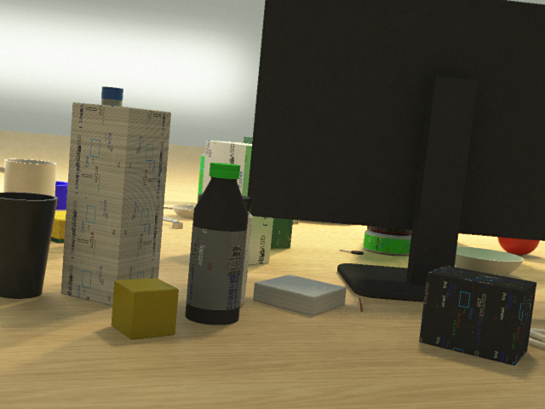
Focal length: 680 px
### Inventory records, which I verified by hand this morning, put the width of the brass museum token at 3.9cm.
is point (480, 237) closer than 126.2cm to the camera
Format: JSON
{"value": false}

